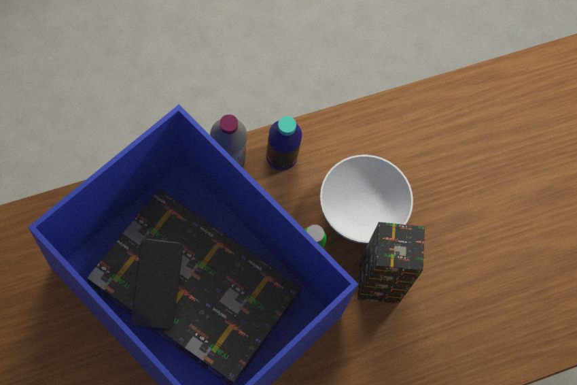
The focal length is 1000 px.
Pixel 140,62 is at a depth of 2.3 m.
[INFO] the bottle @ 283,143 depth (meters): 1.38
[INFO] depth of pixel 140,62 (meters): 2.3
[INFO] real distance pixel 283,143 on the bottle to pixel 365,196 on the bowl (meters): 0.16
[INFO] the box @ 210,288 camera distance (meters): 1.35
